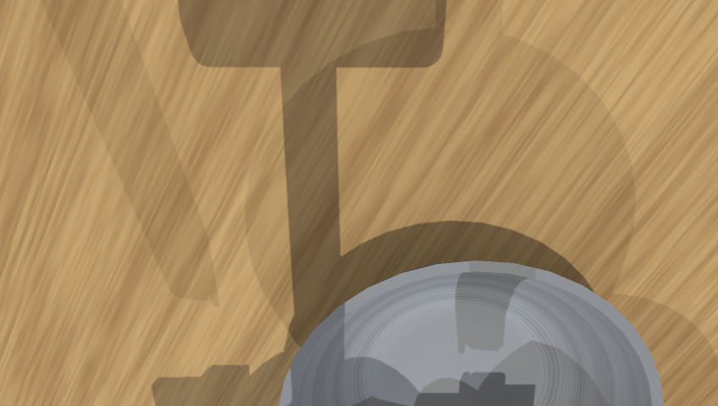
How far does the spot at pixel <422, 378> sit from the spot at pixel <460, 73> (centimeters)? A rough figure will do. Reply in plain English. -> Straight line: 10 centimeters.
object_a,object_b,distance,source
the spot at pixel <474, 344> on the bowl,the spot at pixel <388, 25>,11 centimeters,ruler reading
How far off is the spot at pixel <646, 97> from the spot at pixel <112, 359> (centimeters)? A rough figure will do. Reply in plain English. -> It comes to 20 centimeters.
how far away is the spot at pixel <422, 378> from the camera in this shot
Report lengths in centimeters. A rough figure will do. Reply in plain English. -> It's 18 centimeters away.
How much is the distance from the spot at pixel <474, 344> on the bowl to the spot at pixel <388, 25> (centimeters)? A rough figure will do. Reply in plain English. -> The answer is 11 centimeters.
